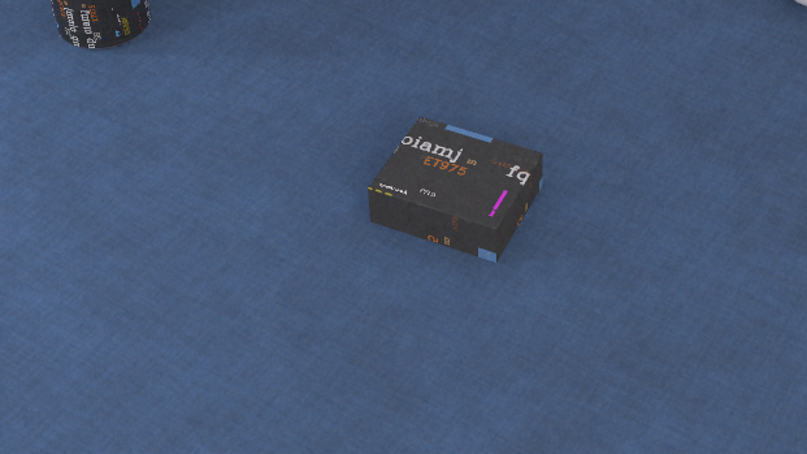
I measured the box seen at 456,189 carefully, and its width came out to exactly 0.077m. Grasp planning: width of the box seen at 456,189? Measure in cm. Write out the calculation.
True size = 7.7 cm (your figure)
So the width is 7.7 cm.
